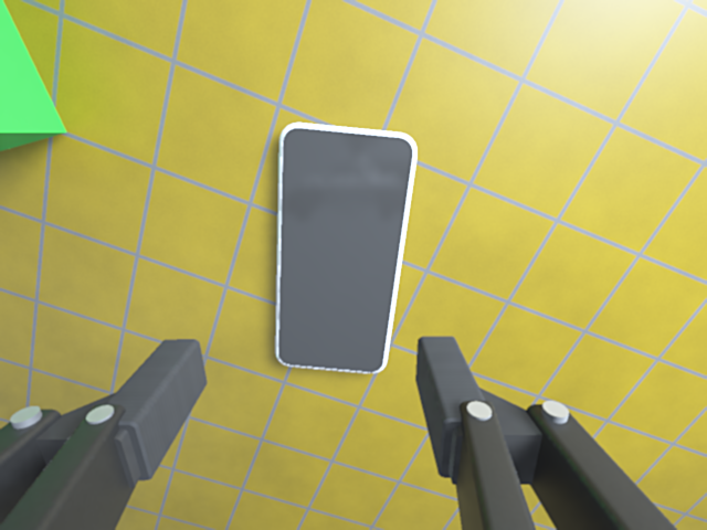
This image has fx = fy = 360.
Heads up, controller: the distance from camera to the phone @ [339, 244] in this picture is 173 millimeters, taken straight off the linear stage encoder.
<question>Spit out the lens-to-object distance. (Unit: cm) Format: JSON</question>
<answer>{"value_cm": 17.3}</answer>
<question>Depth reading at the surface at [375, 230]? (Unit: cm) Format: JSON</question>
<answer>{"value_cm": 17}</answer>
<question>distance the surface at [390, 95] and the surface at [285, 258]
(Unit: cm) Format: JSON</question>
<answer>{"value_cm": 8.9}</answer>
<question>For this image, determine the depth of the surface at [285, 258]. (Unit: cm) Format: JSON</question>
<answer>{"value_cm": 17.6}</answer>
